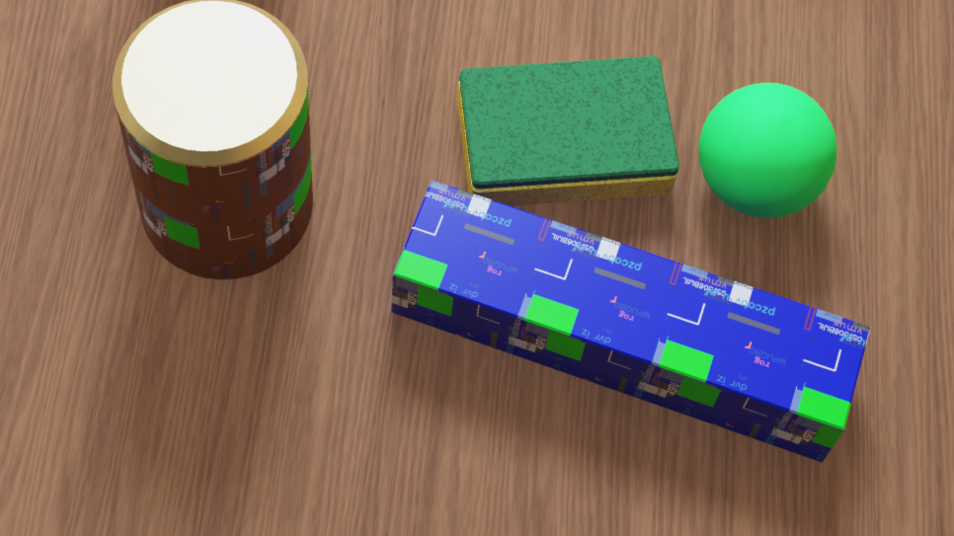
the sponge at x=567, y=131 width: 6.1 cm.
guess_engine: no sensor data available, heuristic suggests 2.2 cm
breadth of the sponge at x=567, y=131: 6.1 cm.
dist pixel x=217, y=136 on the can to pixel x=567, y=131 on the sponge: 17.2 cm.
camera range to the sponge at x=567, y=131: 77.5 cm.
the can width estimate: 7.1 cm.
